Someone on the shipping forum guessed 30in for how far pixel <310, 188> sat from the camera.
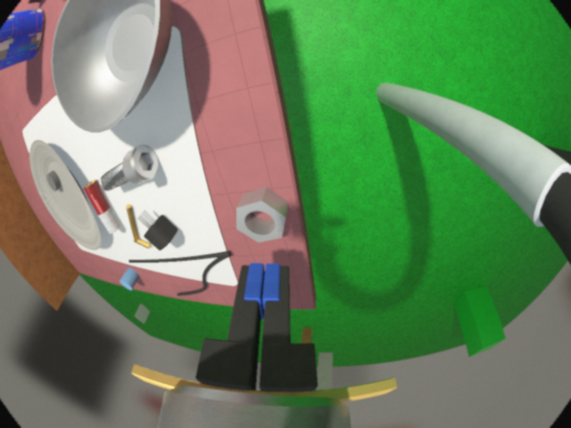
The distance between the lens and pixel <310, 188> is 39in.
